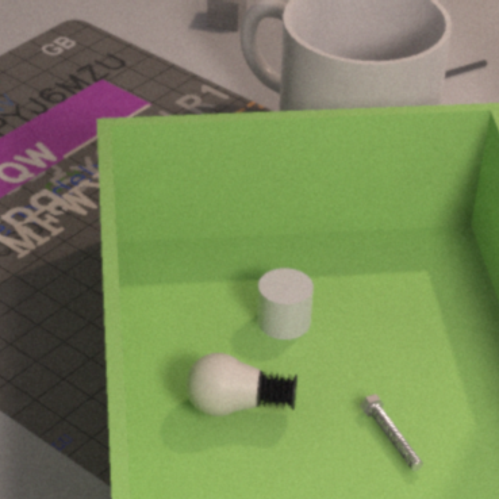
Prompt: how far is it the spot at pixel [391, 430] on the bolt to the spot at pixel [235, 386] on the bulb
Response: About 7.2 cm.

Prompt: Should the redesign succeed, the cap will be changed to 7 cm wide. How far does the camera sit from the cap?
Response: Looks like 64 cm.

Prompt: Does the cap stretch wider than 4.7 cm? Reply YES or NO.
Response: NO

